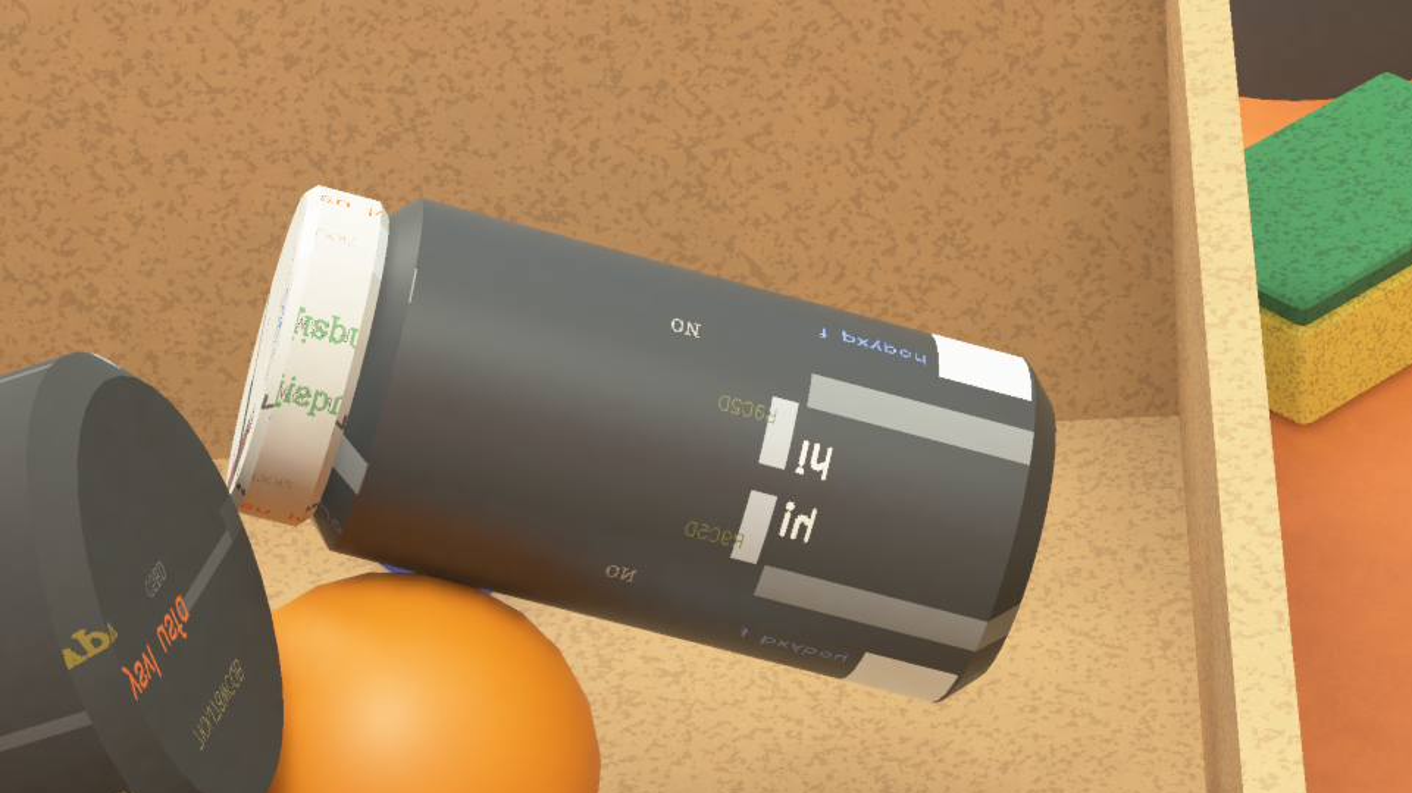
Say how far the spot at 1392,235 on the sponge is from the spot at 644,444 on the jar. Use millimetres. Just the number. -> 295
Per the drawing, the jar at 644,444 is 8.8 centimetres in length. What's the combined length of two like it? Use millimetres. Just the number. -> 176
